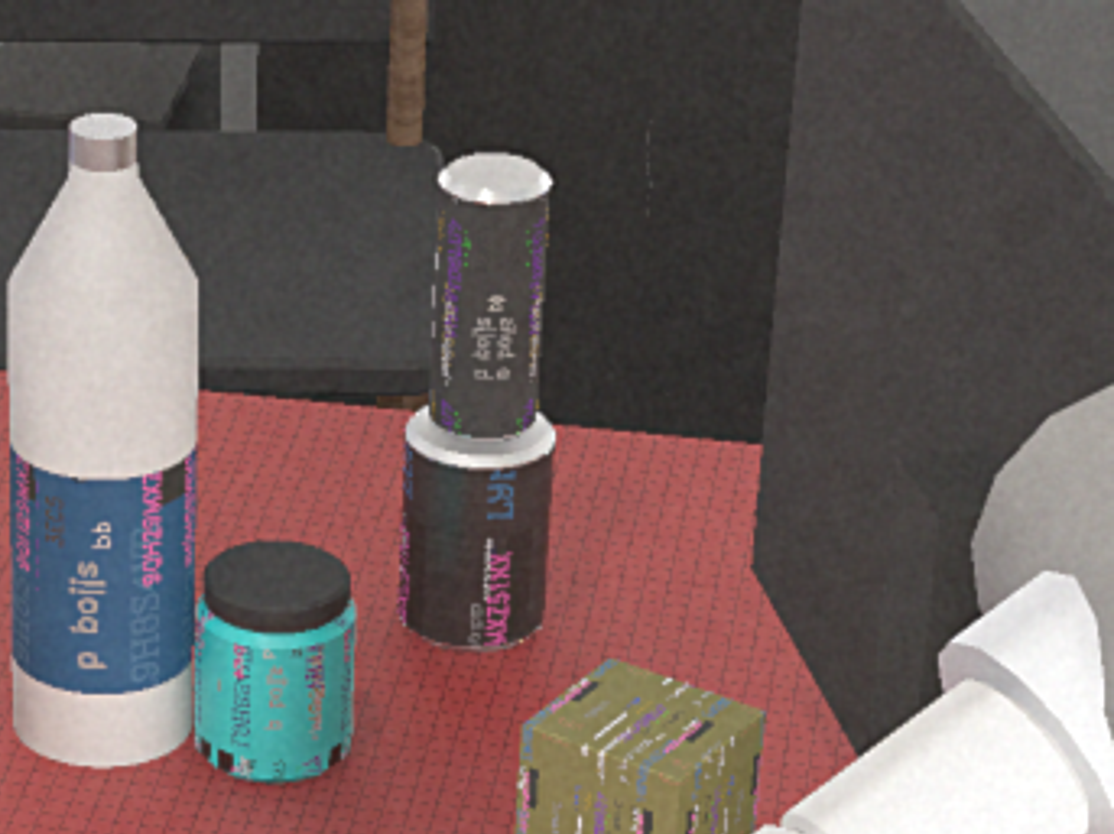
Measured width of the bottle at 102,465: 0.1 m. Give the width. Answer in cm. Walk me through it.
Physical size = 10.0 cm (from the question)
So the width is 10.0 cm.
